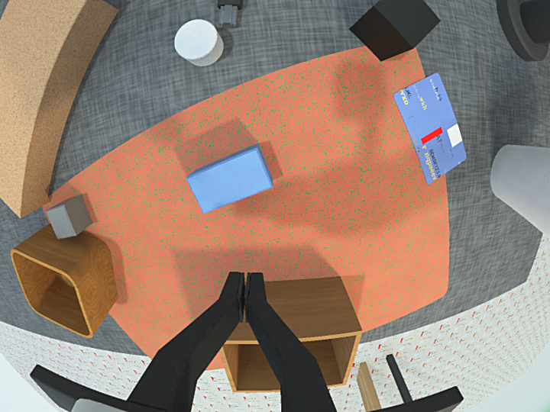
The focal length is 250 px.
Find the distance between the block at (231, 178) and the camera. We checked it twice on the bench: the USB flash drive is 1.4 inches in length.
About 6.4 inches.
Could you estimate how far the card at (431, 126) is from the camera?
About 7 inches.
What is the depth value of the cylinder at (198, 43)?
About 5.2 inches.
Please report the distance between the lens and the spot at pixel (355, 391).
About 59.9 inches.
